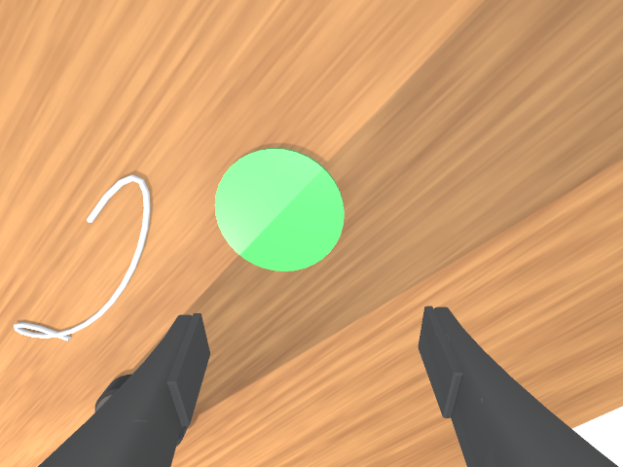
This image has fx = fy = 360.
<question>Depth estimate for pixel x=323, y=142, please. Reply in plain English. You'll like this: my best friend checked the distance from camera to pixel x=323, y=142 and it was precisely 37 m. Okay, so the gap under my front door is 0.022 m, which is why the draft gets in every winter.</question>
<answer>37 m can't be right. It looks like about 0.237 m.</answer>
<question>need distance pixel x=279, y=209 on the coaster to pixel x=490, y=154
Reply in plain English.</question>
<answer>0.143 m</answer>
